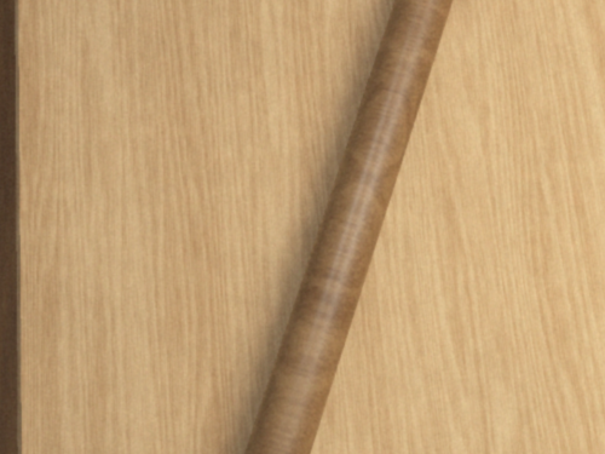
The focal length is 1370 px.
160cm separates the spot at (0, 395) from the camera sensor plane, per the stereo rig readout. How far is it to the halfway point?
80cm.
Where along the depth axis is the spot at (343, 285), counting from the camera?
72.7cm.
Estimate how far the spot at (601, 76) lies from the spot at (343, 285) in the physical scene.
21cm.
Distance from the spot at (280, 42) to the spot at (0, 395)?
90.9cm.
